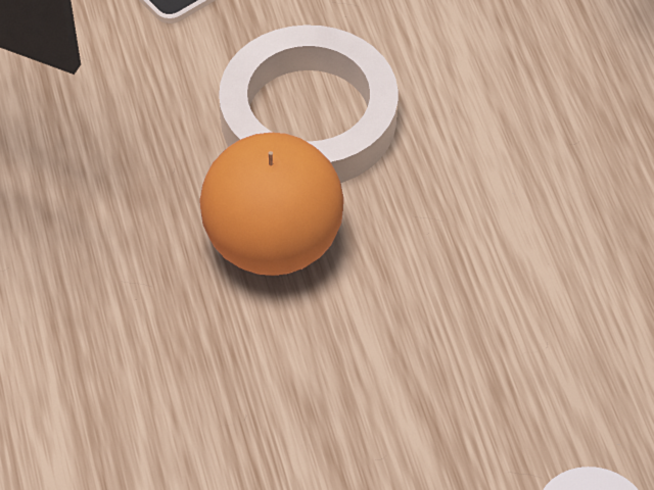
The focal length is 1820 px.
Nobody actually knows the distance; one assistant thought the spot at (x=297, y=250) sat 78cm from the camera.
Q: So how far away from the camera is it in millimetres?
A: 1031 mm.
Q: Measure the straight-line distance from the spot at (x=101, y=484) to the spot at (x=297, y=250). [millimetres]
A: 170 mm.
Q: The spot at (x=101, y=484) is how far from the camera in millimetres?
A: 997 mm.
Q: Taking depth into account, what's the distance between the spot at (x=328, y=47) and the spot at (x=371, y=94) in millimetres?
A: 46 mm.
